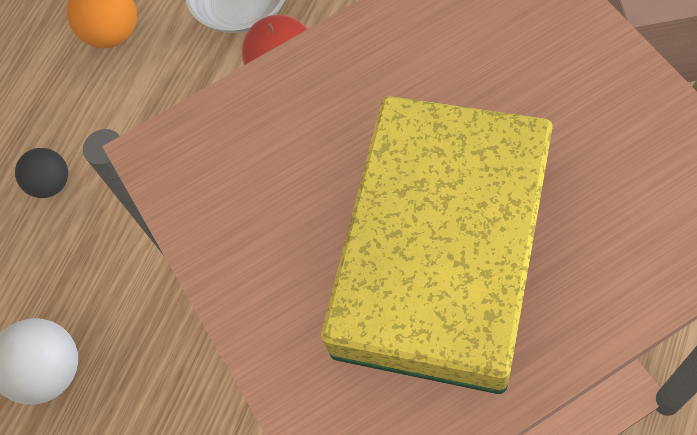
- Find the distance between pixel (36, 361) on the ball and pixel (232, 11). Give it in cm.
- about 36.6 cm
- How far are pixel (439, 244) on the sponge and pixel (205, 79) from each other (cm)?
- about 50.6 cm
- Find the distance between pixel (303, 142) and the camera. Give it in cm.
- about 40.2 cm
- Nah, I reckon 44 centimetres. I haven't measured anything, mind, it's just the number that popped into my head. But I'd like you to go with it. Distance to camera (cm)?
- about 40.2 cm
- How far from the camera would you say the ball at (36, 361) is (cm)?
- about 64.6 cm
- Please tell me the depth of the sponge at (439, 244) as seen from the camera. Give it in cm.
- about 34.5 cm
